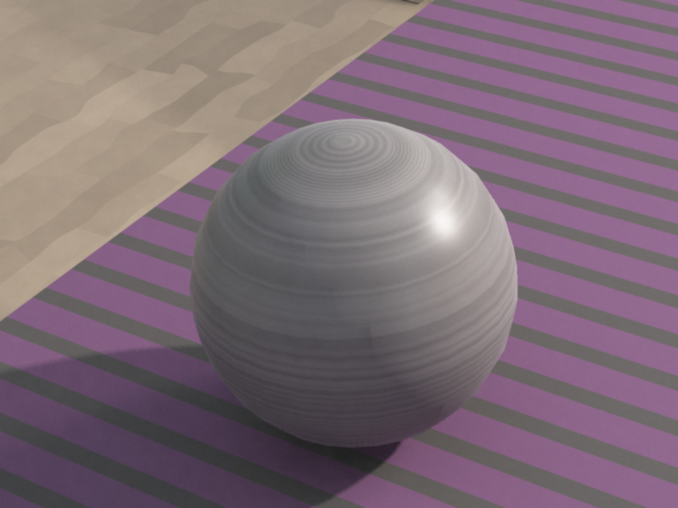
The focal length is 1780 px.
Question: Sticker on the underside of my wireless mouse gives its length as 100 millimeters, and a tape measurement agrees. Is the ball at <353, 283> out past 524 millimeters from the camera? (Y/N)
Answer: N

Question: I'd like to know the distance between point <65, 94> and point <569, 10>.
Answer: Close to 1508 millimeters.

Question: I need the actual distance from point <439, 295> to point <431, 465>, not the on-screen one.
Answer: Close to 48 millimeters.

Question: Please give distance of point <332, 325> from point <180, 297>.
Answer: It's about 99 millimeters.

